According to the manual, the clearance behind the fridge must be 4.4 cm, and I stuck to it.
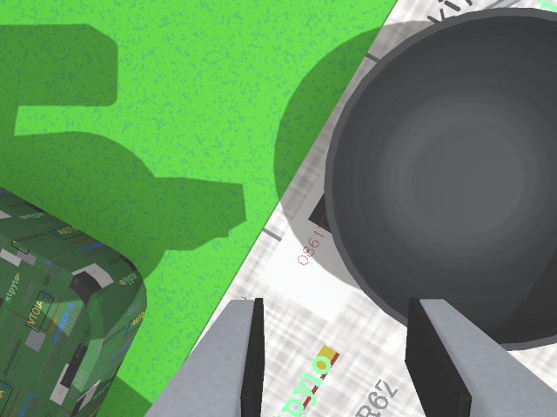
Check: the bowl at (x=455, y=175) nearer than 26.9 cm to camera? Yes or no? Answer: Yes
